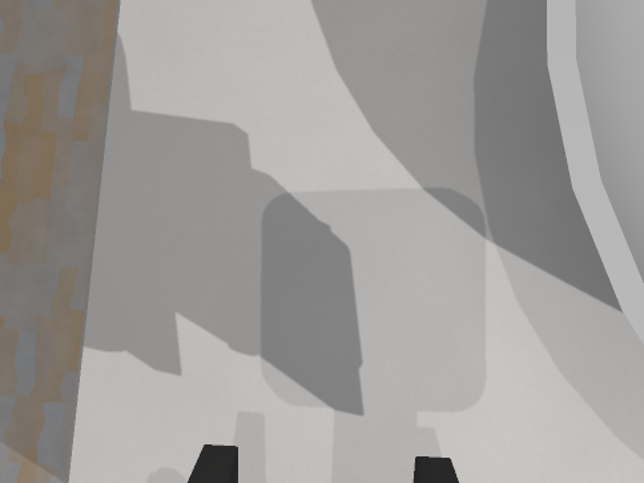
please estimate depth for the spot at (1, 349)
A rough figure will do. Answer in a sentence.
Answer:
It's roughly 120 centimetres from the lens.
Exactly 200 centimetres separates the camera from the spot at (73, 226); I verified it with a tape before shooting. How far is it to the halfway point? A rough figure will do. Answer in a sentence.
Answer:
That would be 100 centimetres.
